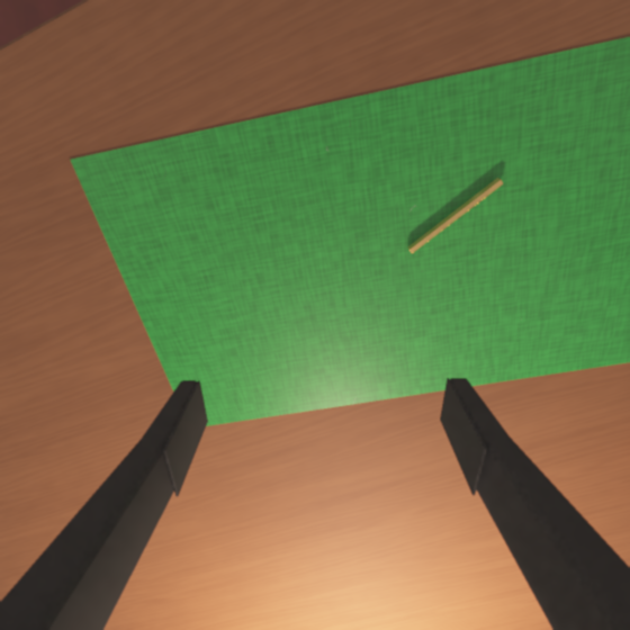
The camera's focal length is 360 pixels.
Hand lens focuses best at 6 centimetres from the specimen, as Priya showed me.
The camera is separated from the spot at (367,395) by 29 centimetres.
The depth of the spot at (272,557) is 38 centimetres.
